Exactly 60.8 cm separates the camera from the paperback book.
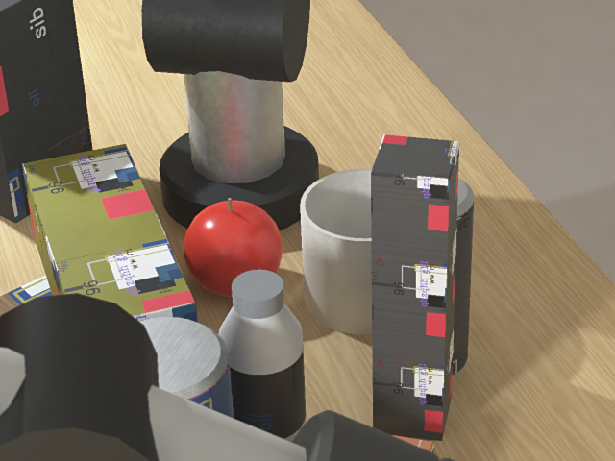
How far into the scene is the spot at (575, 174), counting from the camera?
242.9 cm
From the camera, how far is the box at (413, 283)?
86.5 cm
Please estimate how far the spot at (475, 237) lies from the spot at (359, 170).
11.7 cm
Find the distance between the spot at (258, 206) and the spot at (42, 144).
17.3 cm
